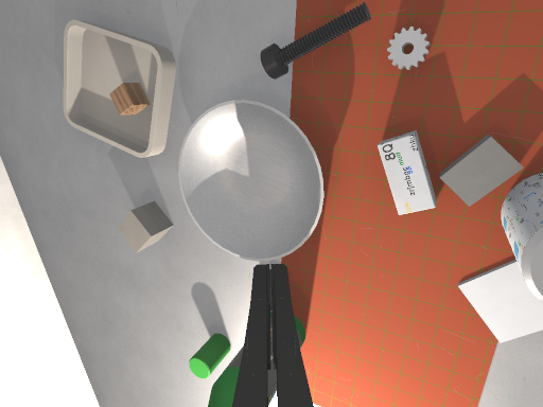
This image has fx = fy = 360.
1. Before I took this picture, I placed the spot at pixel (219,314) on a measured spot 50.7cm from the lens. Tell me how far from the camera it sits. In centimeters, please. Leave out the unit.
50.7
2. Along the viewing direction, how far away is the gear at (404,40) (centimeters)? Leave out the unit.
30.1
